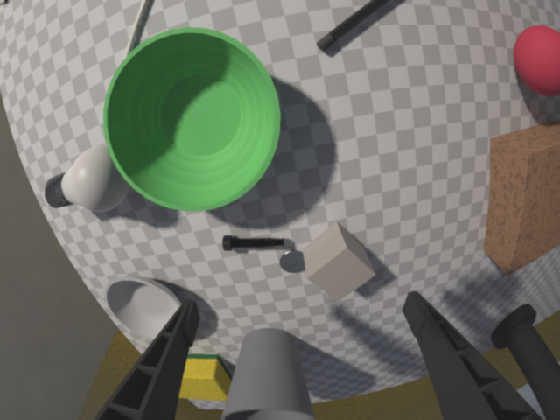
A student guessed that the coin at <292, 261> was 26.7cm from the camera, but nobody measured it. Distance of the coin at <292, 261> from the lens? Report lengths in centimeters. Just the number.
21.4

